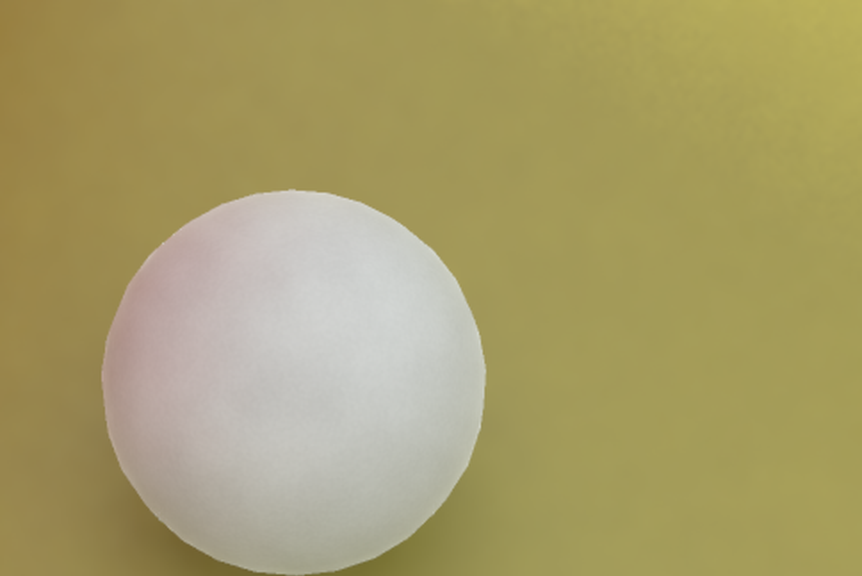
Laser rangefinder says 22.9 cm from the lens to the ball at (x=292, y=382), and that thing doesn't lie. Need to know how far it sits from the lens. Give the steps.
Distance from the camera = 22.9 cm (from the question)
So the depth is 22.9 cm.
